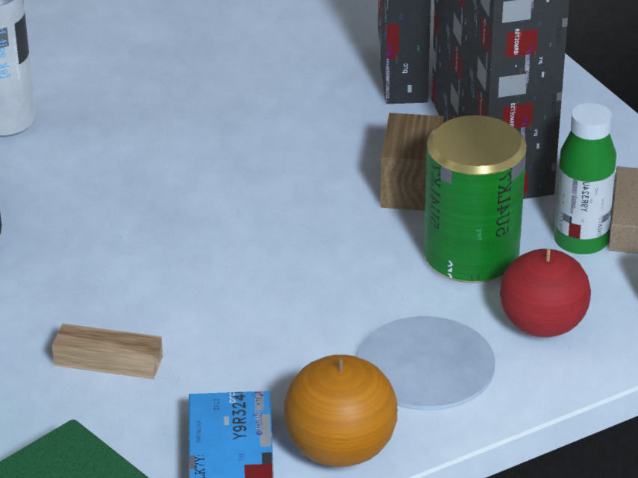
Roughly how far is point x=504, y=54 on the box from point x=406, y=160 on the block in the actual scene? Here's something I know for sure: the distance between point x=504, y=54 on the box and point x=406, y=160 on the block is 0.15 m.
0.15 m
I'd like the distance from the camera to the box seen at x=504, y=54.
2.05 m
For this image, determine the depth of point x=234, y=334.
2 m
